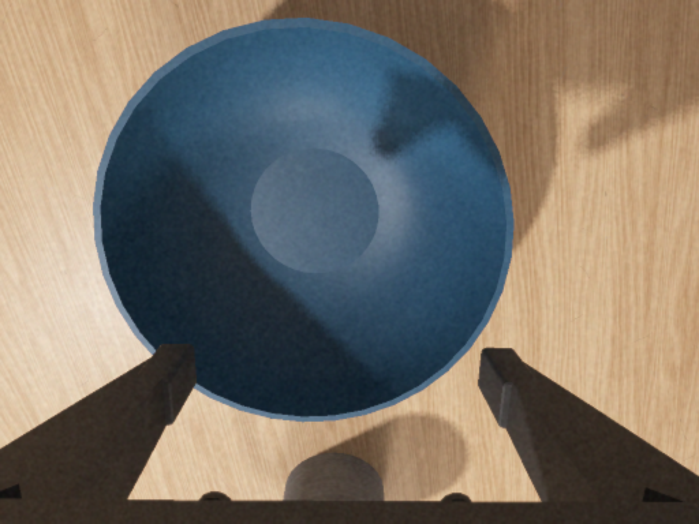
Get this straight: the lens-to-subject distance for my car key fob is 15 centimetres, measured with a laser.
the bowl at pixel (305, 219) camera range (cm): 25.2
